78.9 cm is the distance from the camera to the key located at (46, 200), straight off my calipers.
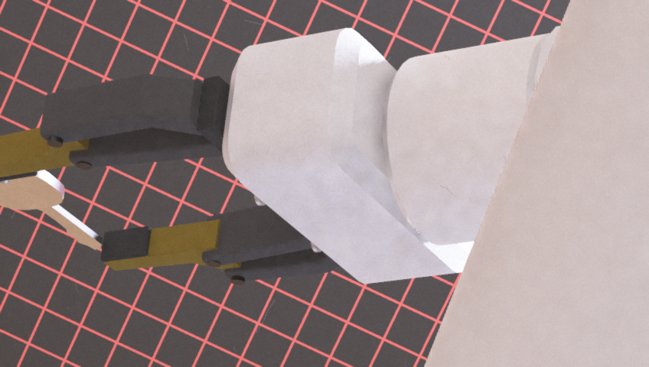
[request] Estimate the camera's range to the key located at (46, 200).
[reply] 78.9 cm
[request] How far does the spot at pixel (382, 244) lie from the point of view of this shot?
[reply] ~73.6 cm
